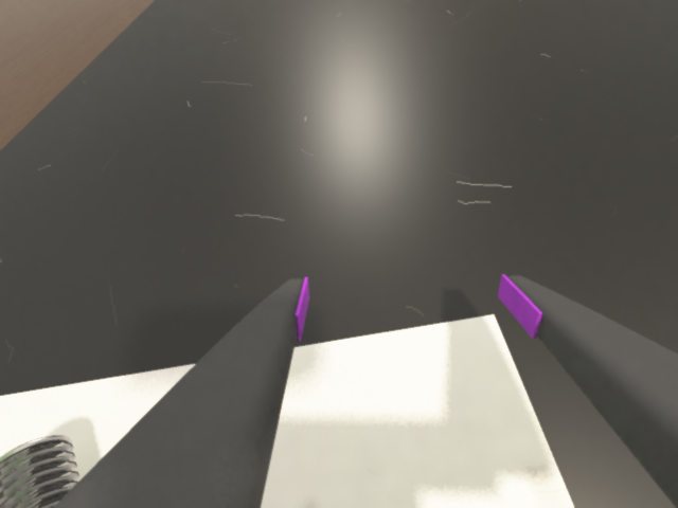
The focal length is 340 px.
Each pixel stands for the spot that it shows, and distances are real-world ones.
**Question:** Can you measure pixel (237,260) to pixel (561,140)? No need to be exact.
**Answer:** 19 centimetres

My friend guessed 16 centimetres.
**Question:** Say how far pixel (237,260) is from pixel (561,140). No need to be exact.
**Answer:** 19 centimetres

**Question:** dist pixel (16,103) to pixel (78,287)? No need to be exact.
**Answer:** 253 centimetres

